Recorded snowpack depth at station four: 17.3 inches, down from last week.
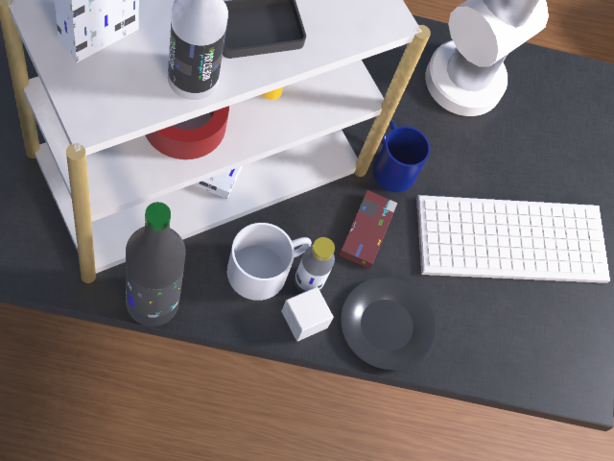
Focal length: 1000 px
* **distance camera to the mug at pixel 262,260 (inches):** 58.8
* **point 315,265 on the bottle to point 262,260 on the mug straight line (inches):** 4.9
